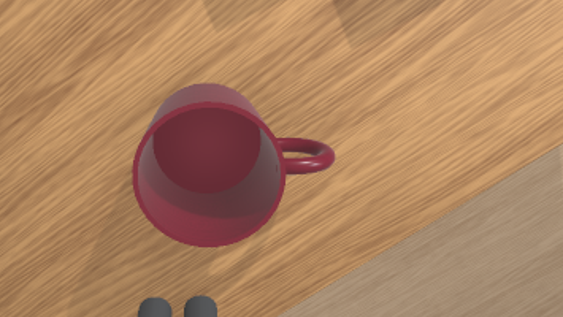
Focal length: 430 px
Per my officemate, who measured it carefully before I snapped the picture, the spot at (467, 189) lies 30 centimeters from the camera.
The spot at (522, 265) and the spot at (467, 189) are 94 centimeters apart.
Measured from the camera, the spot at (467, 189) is 30 centimeters away.
